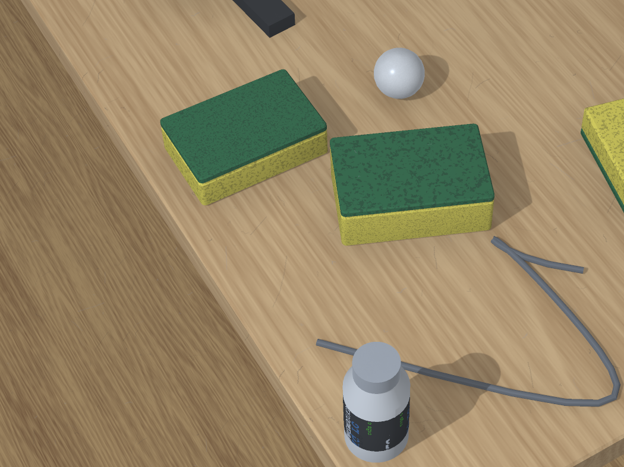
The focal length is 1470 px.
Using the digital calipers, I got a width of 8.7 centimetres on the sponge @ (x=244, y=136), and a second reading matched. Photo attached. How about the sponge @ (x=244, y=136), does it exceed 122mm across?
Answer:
no
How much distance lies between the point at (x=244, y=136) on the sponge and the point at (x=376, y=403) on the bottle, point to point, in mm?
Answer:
317
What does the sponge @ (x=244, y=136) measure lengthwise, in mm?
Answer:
130
